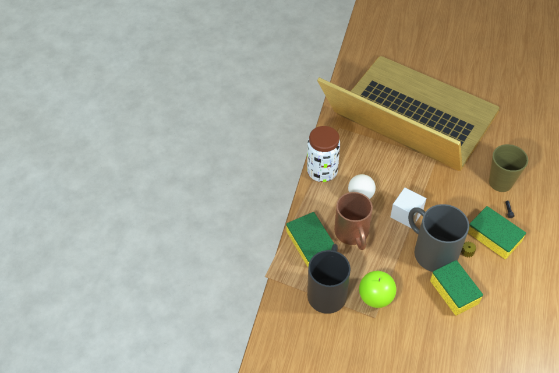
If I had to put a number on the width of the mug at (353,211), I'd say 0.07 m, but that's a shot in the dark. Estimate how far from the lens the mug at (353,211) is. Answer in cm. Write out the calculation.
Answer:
Physical span ~ 6.8 cm
Endpoints: (335, 217), (370, 222)
Apparent span = sqrt((370 - 335)**2 + (222 - 217)**2) = 35 px
Focal length ~ 720 px
Distance from the camera = focal length * physical span / apparent span = 720 * 6.8 / 35 = 139.9 cm
